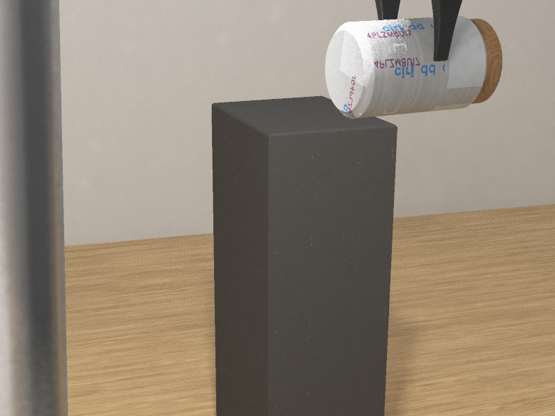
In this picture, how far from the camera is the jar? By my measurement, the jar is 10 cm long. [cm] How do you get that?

True size = 10.0 cm (from the question)
Edges: (325, 71), (502, 61)
Size in pixels = √((502 - 325)² + (71 - 61)²) = 177 px
Focal length ≈ 1010 px
Distance = focal length × true size / size in pixels = 1010 × 10.0 / 177 = 57.1 cm
